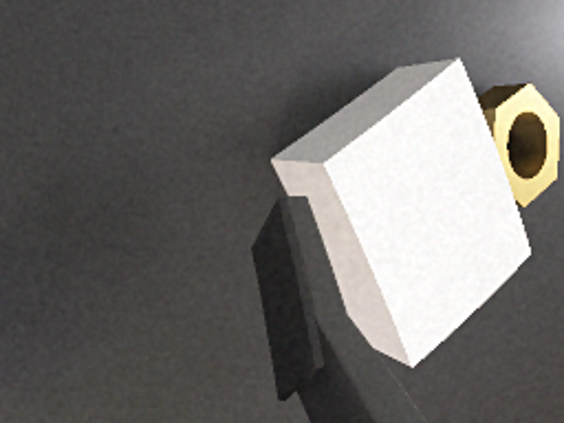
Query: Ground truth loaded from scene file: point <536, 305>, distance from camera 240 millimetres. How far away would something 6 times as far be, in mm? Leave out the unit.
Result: 1440
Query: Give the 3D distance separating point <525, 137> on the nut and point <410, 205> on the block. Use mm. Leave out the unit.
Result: 74
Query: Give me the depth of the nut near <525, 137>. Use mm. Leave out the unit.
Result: 217
